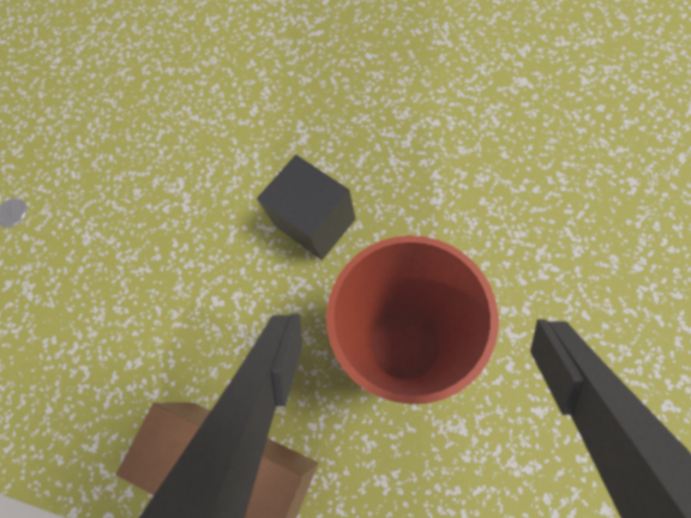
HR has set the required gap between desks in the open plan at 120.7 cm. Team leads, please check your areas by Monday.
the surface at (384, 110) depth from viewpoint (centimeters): 30.6
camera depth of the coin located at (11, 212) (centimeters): 31
